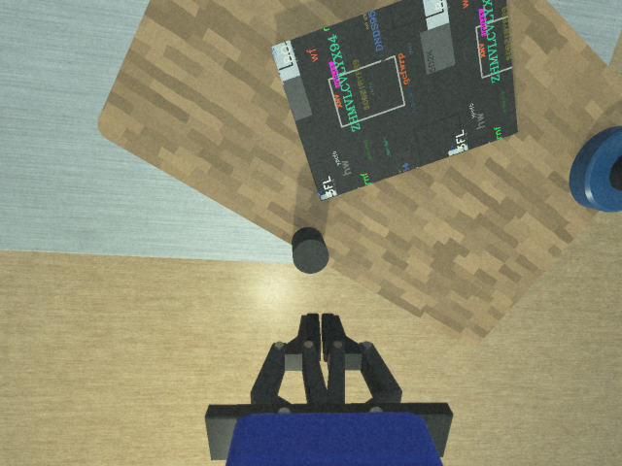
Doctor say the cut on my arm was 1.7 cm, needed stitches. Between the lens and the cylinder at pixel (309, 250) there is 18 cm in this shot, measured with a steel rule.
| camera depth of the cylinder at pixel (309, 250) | 18 cm |
